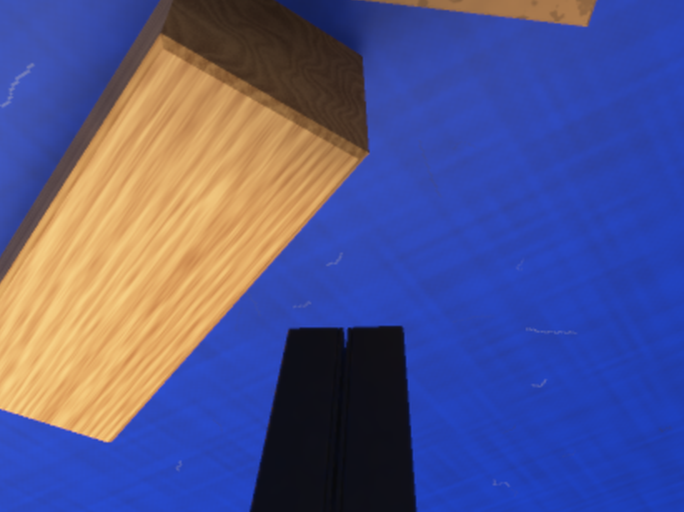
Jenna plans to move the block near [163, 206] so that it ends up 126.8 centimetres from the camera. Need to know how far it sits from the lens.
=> Around 14.9 centimetres.
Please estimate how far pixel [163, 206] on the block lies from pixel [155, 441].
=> That's roughly 14.8 centimetres.
